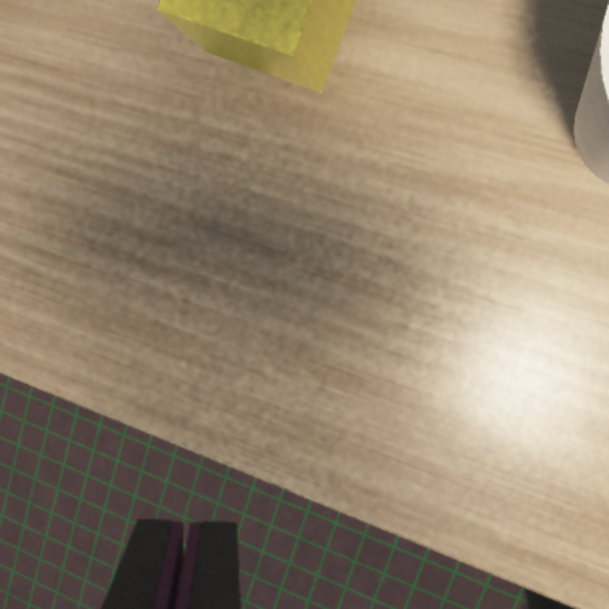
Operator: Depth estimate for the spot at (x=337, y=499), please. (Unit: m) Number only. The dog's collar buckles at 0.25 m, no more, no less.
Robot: 0.322
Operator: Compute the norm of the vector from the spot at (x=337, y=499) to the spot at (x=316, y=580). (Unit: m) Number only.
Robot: 0.891
